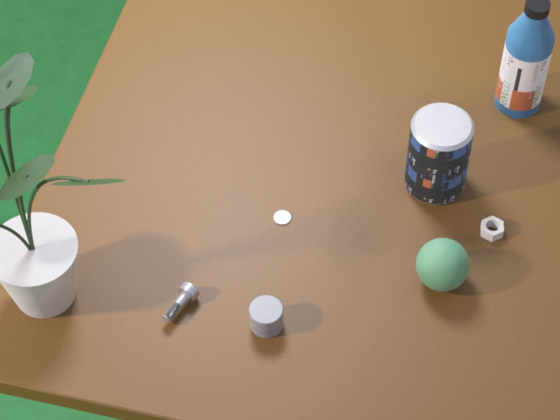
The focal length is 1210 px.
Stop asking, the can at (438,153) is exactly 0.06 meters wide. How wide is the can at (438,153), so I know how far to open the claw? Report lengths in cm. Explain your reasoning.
Real size = 6.0 cm (your figure)
No estimate is needed, so the answer is 6.0 cm.
